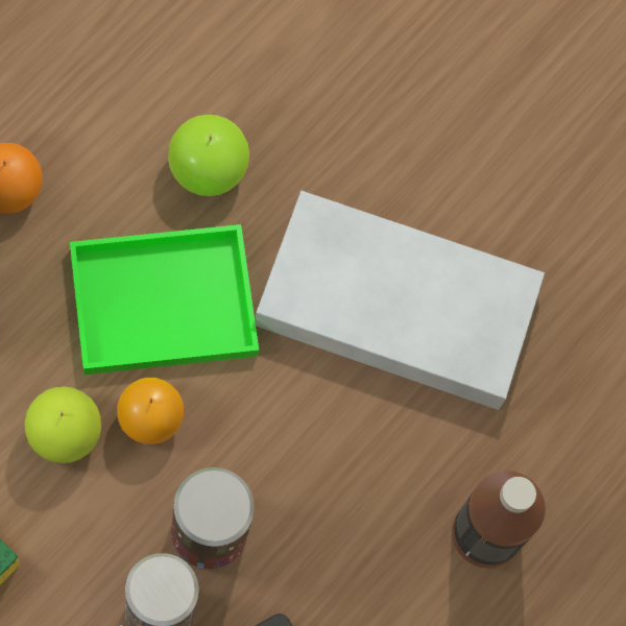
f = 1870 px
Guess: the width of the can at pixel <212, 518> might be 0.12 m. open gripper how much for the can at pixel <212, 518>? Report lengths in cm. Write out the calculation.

Depth ≈ 170.8 cm
Edges: (173, 512), (251, 523)
Apparent size = √((251 − 173)² + (523 − 512)²) = 79 px
Real size = depth × apparent size / focal length = 170.8 × 79 / 1870 = 7.2 cm
